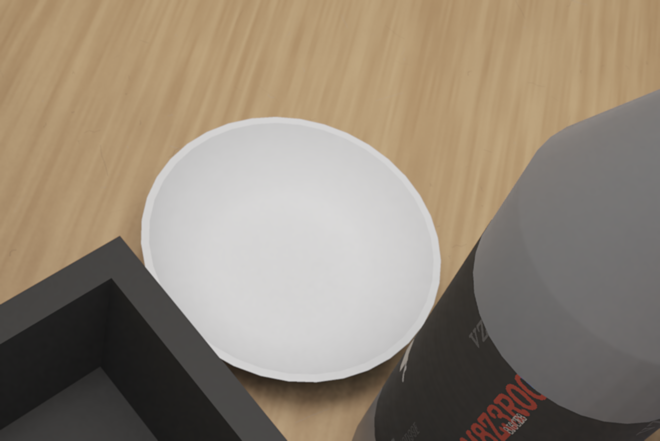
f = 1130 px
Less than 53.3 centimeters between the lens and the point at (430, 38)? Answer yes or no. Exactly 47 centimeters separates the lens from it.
Yes.
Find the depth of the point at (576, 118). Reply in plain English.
It's 46.5 centimeters away.
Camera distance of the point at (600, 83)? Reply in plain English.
47.9 centimeters.
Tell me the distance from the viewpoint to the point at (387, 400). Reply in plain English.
The camera is 32.5 centimeters from the point at (387, 400).
